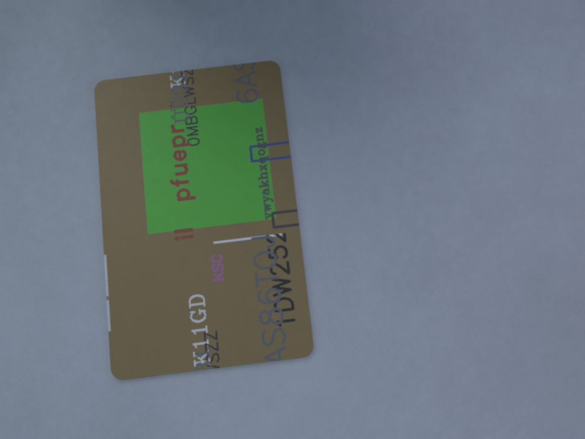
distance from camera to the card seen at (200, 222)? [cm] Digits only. 23.5
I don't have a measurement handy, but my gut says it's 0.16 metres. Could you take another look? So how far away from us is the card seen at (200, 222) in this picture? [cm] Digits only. 23.5
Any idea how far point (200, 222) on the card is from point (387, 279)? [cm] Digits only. 5.4
